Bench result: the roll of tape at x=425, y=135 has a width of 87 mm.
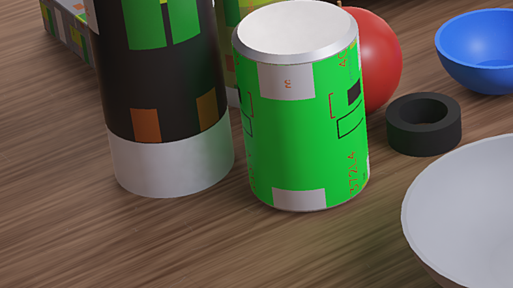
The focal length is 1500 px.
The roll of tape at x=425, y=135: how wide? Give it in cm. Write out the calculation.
Actual size = 8.7 cm (given)
There's nothing to calculate: the width is 8.7 cm.
